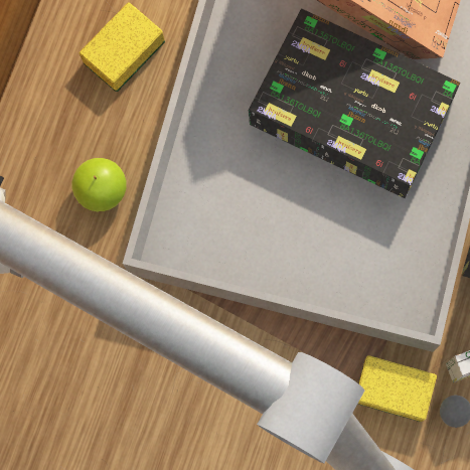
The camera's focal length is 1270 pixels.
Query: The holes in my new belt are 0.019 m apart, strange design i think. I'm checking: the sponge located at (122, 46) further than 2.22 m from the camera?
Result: no
